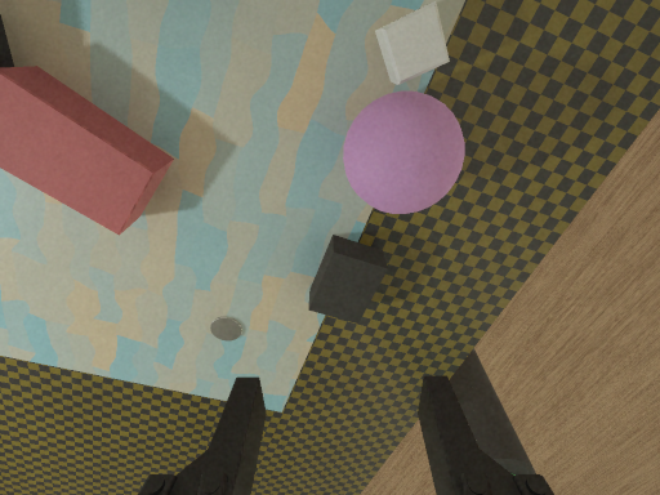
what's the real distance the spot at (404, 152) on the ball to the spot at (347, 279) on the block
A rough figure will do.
4 inches
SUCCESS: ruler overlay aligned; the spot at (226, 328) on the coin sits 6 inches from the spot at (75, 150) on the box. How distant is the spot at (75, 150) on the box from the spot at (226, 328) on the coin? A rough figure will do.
6 inches
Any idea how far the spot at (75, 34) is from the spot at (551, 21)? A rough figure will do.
9 inches
